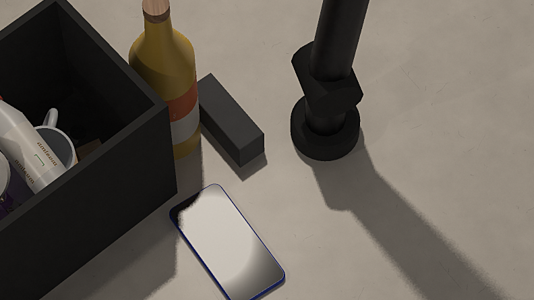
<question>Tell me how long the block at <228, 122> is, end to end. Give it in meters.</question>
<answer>0.11 m</answer>
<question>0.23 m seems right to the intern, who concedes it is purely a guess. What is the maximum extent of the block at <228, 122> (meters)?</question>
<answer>0.11 m</answer>
